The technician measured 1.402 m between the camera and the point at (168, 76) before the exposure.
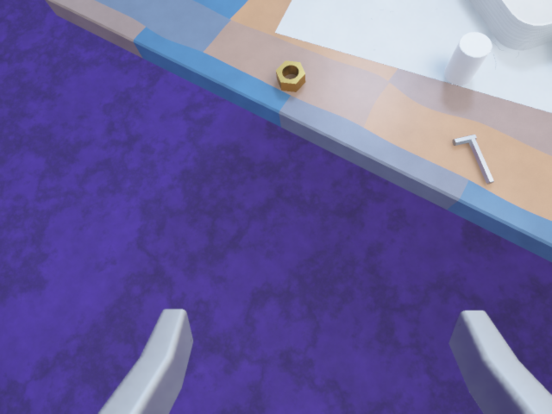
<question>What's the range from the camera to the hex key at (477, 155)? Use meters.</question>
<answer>0.366</answer>
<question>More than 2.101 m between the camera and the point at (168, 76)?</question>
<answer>no</answer>
